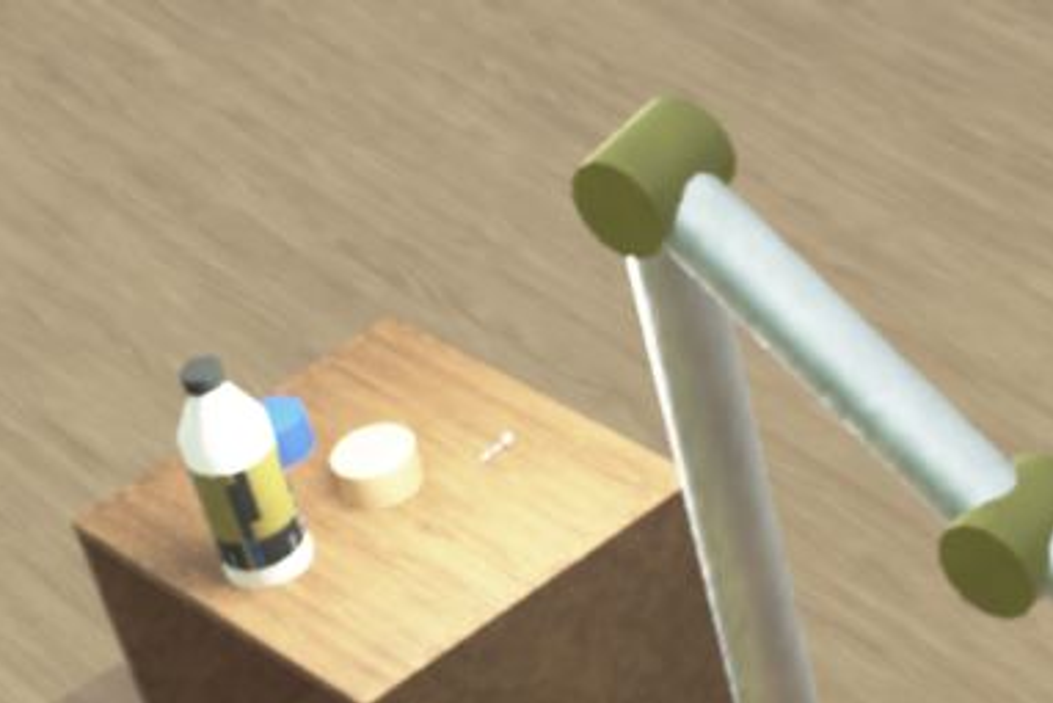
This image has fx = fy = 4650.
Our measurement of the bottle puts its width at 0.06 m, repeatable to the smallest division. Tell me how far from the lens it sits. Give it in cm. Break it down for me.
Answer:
Physical size ≈ 6.0 cm (from the question)
Endpoints: (194, 486), (279, 455)
Apparent size = √((279 - 194)² + (486 - 455)²) = 90 px
Depth = focal length · physical size / apparent size = 4650 · 6.0 / 90 = 310.0 cm
